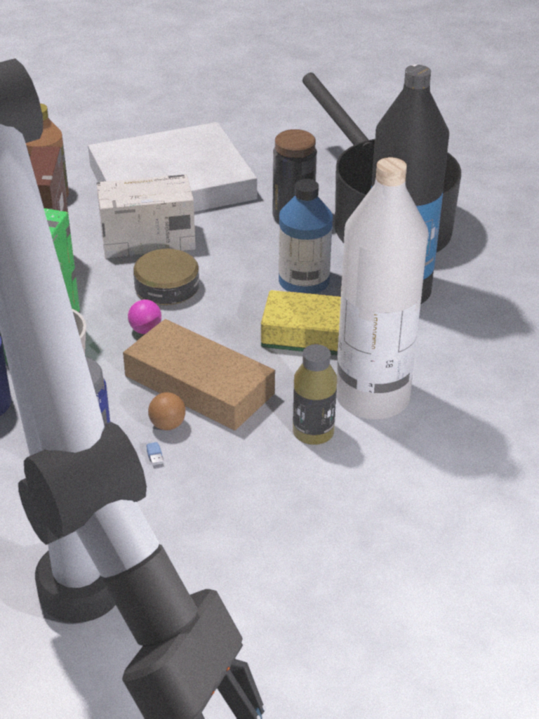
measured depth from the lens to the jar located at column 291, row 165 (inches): 64.5
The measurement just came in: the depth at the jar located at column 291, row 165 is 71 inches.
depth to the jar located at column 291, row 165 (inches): 71
